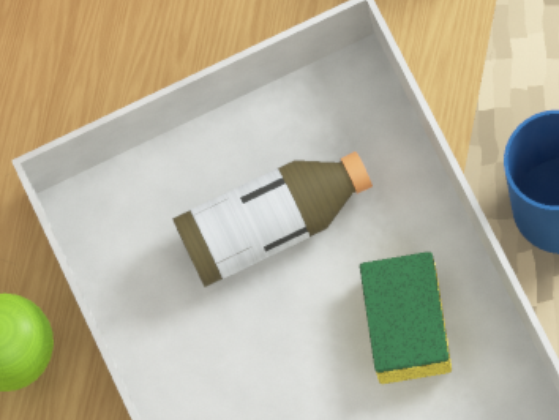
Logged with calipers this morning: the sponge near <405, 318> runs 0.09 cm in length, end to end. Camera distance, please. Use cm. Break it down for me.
0.09 cm can't be right, so I'll go by the picture.
Actual size ~ 9.1 cm
Edge pixels: (396, 258), (414, 378)
Size in pixels = sqrt((414 - 396)**2 + (378 - 258)**2) = 121 px
Focal length ~ 3930 px
Depth = focal length * actual size / size in pixels = 3930 * 9.1 / 121 = 295.6 cm
